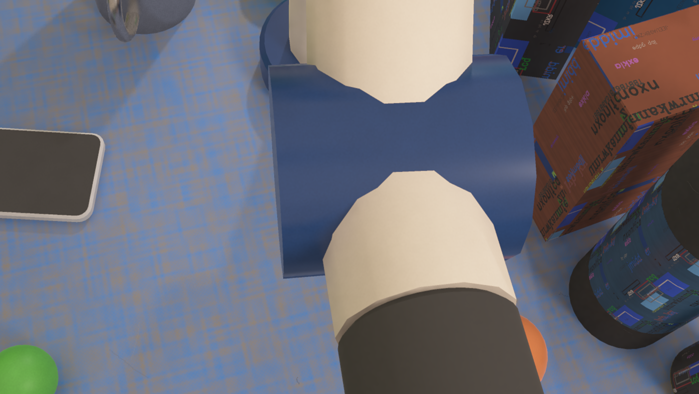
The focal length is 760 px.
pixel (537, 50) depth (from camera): 59cm
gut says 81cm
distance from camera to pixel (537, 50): 59cm
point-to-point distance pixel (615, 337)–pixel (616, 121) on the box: 16.4cm
